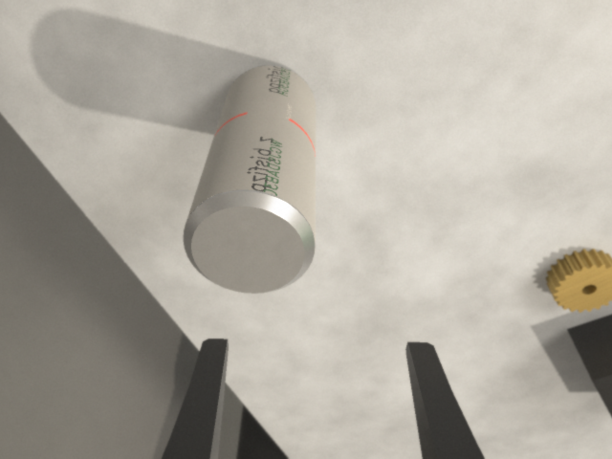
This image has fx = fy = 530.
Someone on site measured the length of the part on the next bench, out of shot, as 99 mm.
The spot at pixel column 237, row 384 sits 483 mm from the camera.
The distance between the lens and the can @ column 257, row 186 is 198 mm.
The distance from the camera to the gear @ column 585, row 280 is 372 mm.
